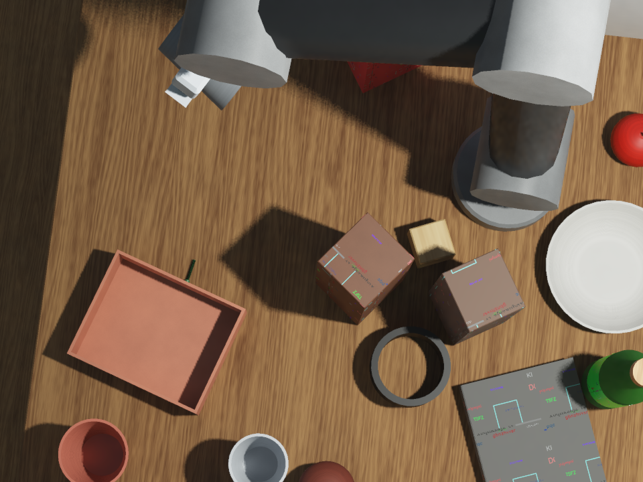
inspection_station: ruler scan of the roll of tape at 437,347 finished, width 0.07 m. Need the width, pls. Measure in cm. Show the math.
Actual size = 7.0 cm (your figure)
No estimate is needed, so the answer is 7.0 cm.
